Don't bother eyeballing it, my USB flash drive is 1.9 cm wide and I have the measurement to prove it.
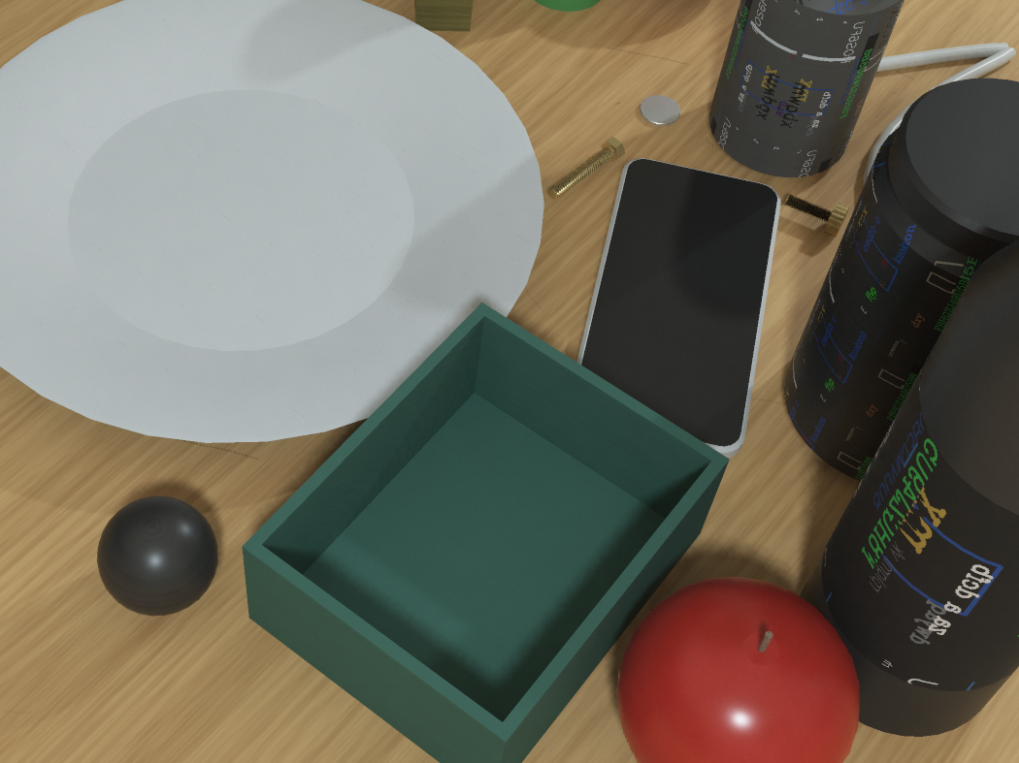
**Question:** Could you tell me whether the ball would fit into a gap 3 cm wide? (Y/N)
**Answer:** N

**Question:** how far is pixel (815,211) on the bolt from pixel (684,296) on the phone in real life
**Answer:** 8 cm

